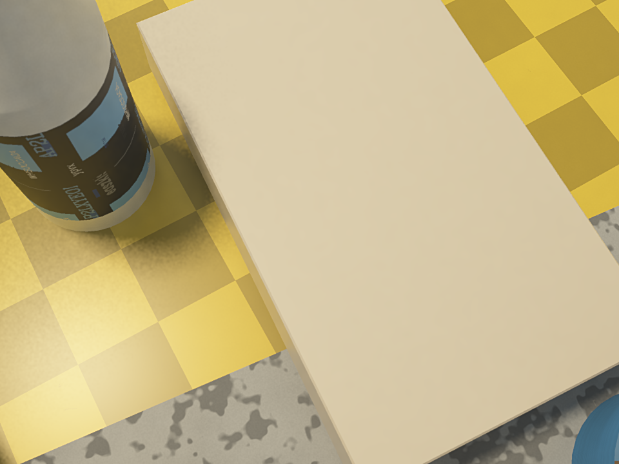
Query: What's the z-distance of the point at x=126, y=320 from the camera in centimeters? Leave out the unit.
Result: 31.4
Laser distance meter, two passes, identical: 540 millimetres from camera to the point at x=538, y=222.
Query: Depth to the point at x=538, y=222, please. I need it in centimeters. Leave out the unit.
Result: 54
